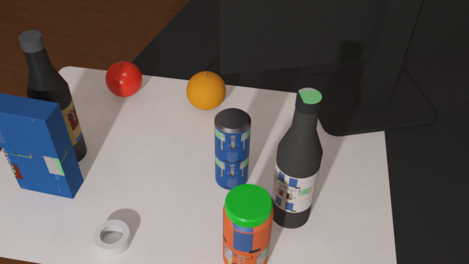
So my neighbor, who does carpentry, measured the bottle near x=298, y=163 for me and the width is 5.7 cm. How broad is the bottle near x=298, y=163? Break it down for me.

Real span = 5.7 cm (given)
No estimate is needed, so the answer is 5.7 cm.
